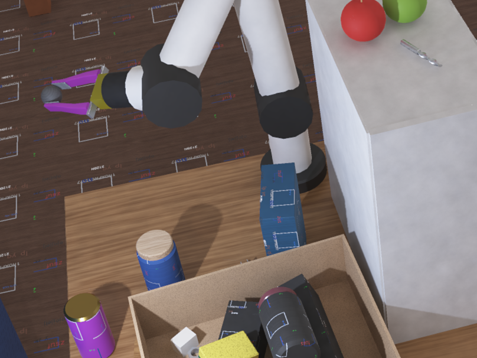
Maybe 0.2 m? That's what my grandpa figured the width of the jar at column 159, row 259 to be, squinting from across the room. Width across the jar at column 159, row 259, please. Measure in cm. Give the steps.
Distance from the camera ≈ 193.3 cm
Edges: (139, 263), (177, 252)
Apparent span = √((177 - 139)² + (263 - 252)²) = 40 px
Focal length ≈ 1060 px
Actual span = distance from the camera × apparent span / focal length = 193.3 × 40 / 1060 = 7.3 cm
